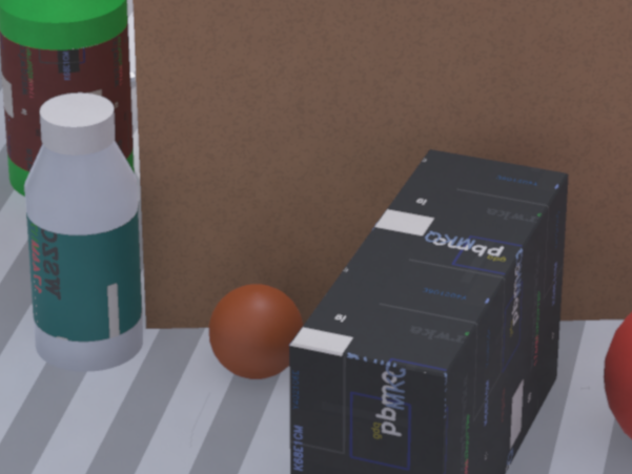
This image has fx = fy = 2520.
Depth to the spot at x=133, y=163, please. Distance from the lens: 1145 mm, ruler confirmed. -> 1145 mm
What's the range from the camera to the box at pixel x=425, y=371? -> About 839 mm
